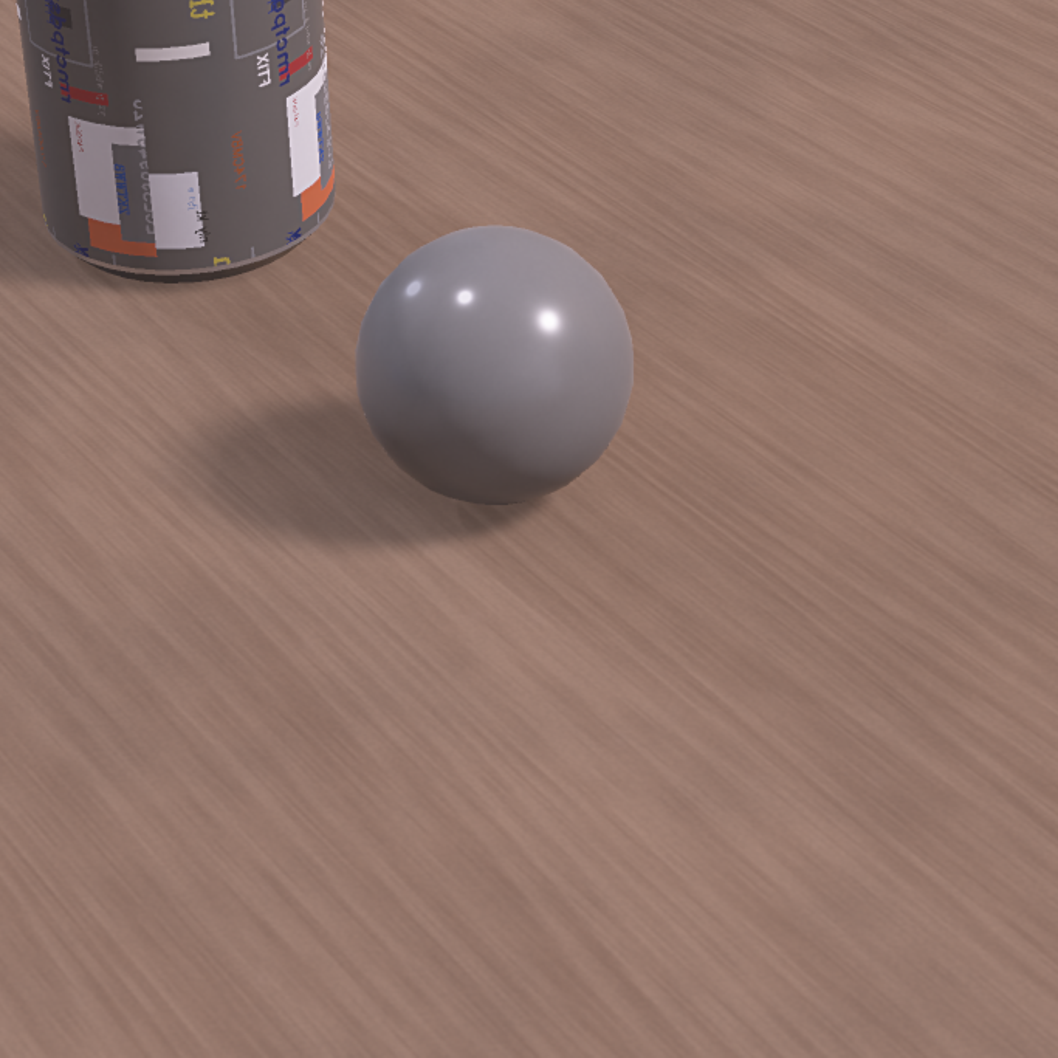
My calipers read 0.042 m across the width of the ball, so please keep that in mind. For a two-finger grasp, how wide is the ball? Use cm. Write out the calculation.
Actual span: about 4.2 cm (as stated)
So the width is 4.2 cm.
